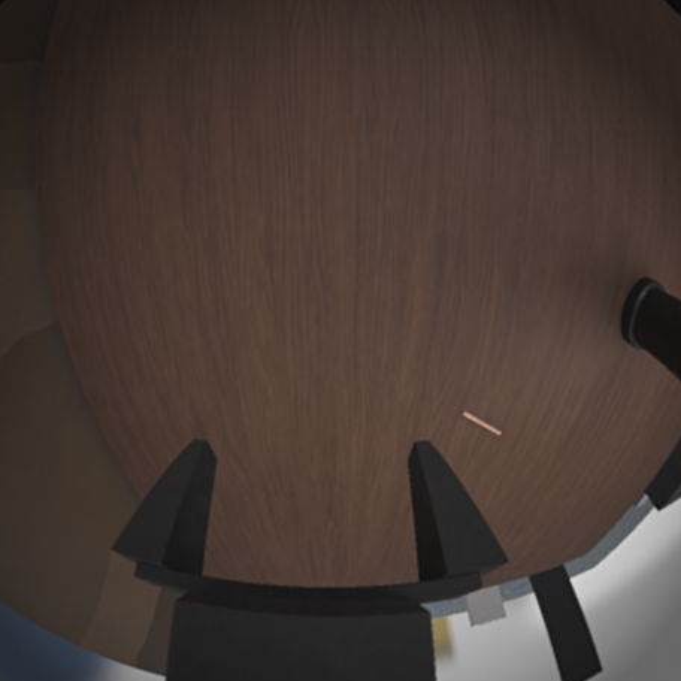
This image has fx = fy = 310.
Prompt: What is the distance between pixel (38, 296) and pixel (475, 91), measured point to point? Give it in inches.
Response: roughly 19 inches

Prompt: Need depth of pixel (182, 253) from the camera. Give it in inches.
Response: roughly 8.9 inches

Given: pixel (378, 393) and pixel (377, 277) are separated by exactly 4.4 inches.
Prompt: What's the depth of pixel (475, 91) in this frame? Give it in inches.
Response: roughly 6.9 inches

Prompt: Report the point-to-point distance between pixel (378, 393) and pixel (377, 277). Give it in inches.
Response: 4.4 inches

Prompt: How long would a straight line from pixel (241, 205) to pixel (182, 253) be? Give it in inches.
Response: roughly 2.5 inches

